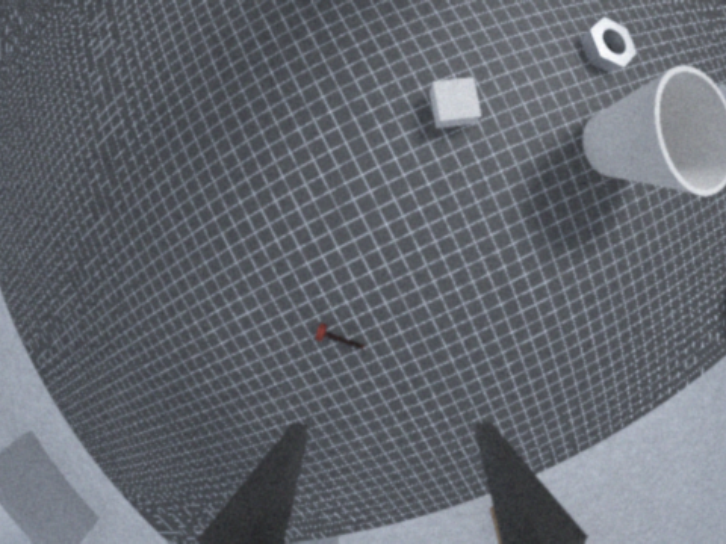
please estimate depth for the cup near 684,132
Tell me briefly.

The depth of the cup near 684,132 is 0.157 m.

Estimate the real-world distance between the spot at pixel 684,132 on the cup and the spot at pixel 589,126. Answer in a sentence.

Measured in 3D, the distance from the spot at pixel 684,132 on the cup to the spot at pixel 589,126 is 0.076 m.

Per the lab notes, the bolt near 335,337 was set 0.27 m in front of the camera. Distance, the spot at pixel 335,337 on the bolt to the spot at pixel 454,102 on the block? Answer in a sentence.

The vector from the spot at pixel 335,337 on the bolt to the spot at pixel 454,102 on the block has a length of 0.191 m.

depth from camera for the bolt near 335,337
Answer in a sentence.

The camera is separated from the bolt near 335,337 by 0.27 m.

